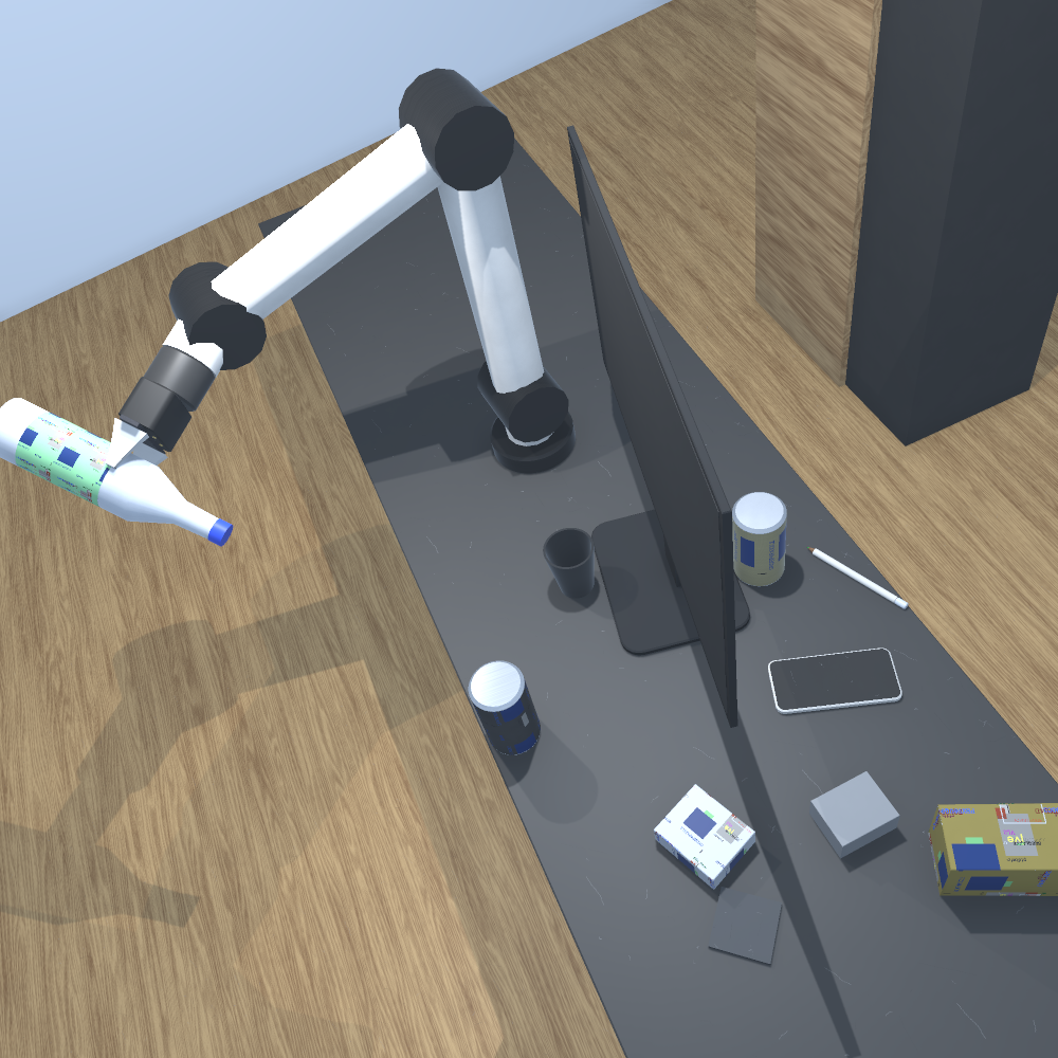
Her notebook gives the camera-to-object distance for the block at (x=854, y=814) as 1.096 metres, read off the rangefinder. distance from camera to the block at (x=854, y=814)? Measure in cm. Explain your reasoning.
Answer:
Distance = 109.6 cm, as given
So the depth is 109.6 cm.
